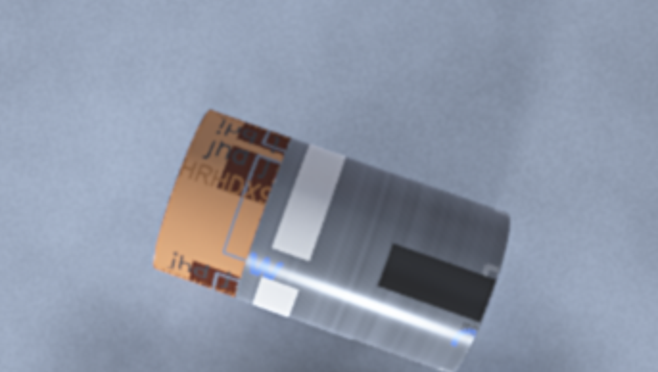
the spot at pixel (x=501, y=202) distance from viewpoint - 26 centimetres
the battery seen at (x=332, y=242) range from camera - 23 centimetres
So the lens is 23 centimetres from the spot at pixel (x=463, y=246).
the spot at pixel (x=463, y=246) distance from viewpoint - 23 centimetres
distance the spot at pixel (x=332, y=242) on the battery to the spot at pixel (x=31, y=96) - 8 centimetres
